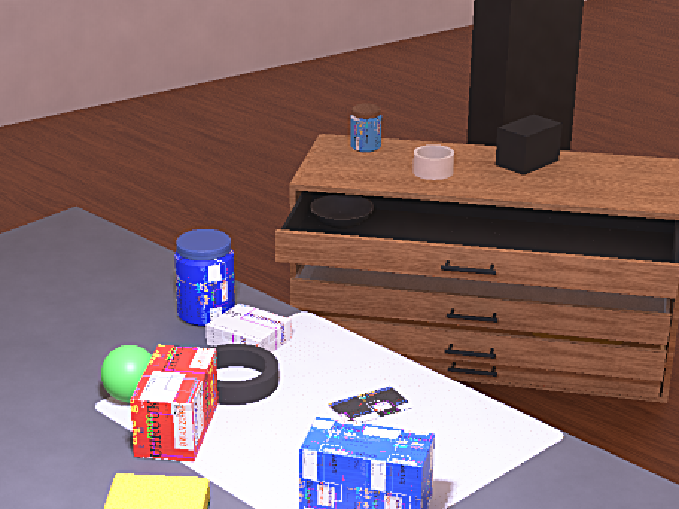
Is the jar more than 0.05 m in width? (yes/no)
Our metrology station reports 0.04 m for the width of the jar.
no

